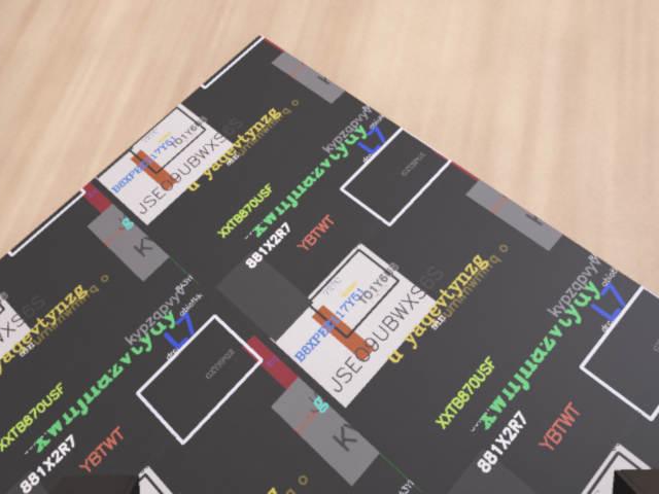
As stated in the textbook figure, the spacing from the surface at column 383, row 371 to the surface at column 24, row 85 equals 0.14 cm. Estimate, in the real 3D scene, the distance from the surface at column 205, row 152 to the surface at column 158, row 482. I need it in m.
0.078 meters.
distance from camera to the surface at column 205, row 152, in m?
0.148 meters.
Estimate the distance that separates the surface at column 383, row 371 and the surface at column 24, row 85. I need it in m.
About 0.142 meters, going by the photo. Is 0.14 cm a typo?
